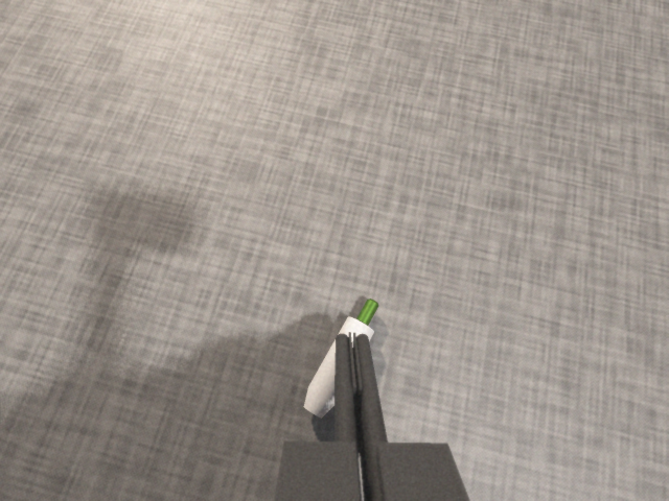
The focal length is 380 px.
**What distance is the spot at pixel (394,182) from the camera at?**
18 centimeters.

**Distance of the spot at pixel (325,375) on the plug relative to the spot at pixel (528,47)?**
19.9 centimeters.

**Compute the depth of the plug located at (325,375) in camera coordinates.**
14.4 centimeters.

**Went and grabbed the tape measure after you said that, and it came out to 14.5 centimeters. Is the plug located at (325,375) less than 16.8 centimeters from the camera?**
Yes.

